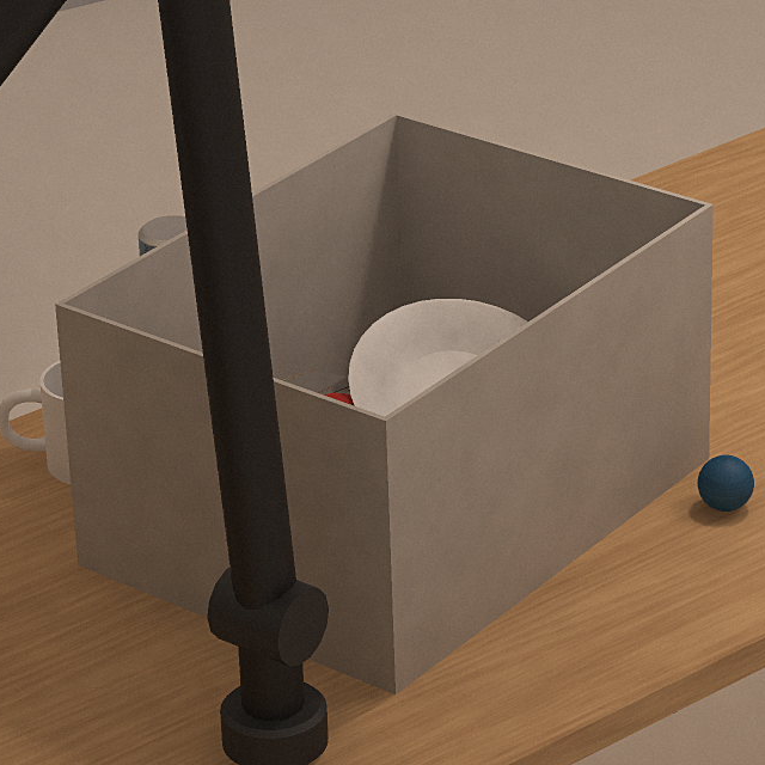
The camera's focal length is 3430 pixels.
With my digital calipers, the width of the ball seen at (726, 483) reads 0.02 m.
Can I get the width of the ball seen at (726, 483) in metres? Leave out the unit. 0.02
